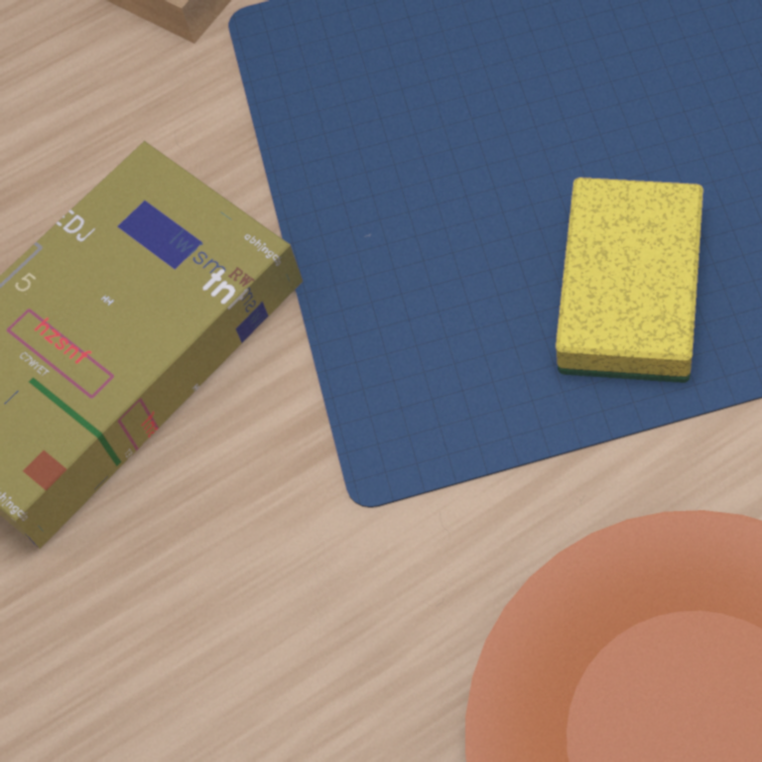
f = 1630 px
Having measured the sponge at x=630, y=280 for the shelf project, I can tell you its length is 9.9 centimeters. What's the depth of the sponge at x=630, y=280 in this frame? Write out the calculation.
Actual size = 9.9 cm (from the question)
Edge pixels: (622, 378), (635, 180)
Size in pixels = √((635 - 622)² + (378 - 180)²) = 198 px
Distance = focal length · actual size / size in pixels = 1630 · 9.9 / 198 = 81.5 cm
